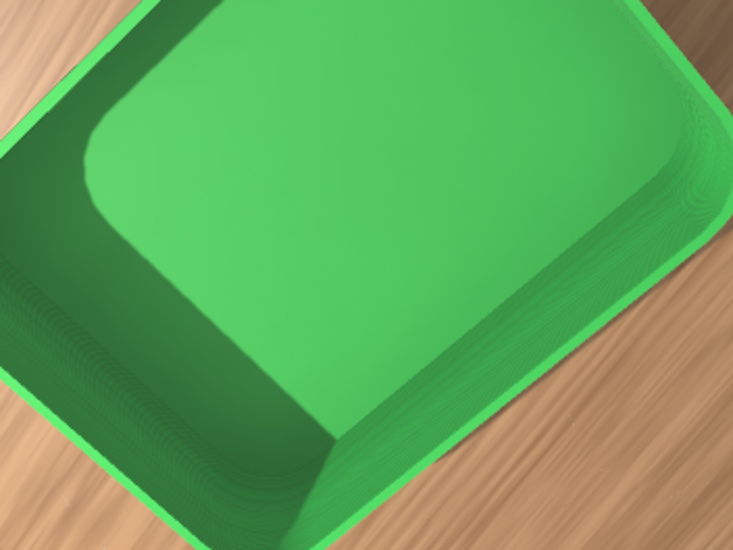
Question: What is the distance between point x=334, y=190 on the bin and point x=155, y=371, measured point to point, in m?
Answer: 0.107 meters.

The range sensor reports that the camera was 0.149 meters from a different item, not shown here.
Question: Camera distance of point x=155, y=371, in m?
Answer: 0.519 meters.

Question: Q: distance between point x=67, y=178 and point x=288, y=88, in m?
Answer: 0.092 meters.

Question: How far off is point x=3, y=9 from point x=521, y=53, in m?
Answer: 0.192 meters.

